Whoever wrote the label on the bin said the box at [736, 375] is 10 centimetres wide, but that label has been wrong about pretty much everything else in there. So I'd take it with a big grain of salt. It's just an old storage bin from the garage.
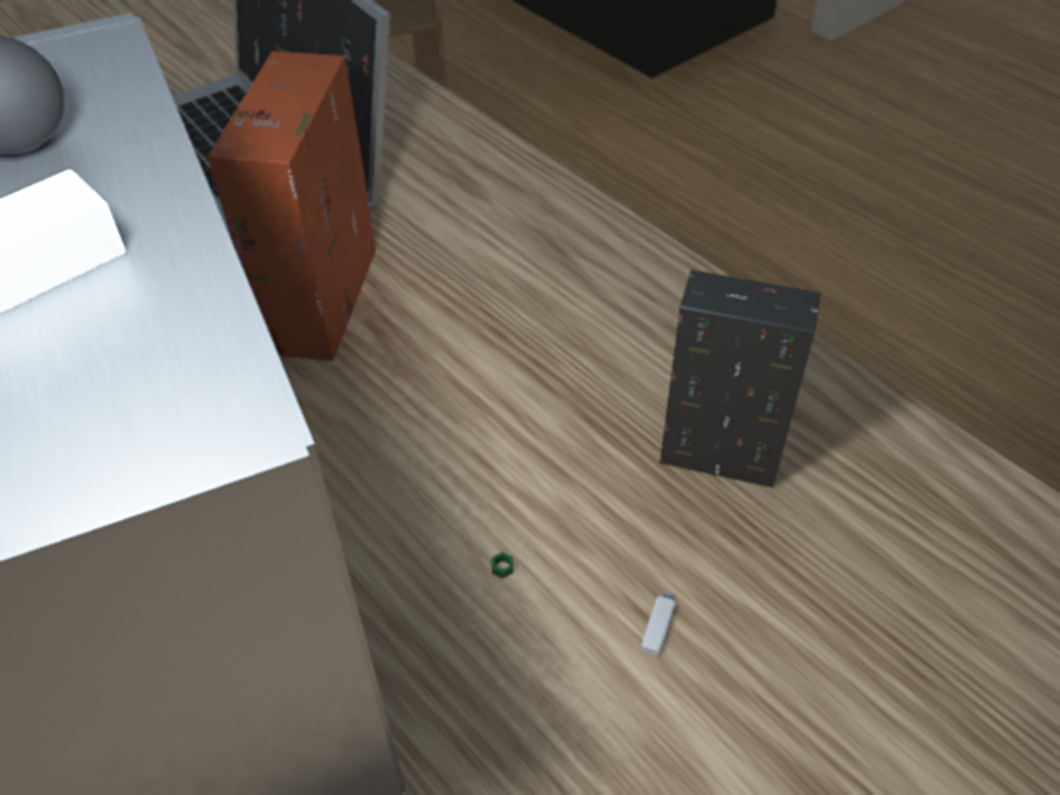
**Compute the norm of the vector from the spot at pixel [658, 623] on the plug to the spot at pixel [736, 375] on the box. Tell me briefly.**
Somewhere around 18.3 centimetres.

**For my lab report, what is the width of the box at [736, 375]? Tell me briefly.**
Something like 8.9 centimetres.

